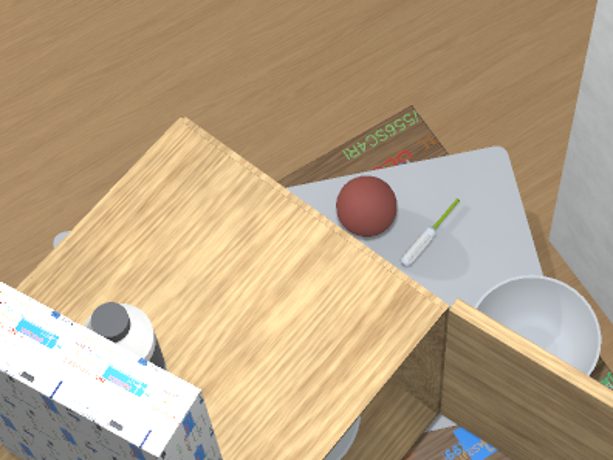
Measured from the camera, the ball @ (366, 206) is 173 centimetres away.
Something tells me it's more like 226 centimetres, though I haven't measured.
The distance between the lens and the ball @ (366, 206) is 173 centimetres.
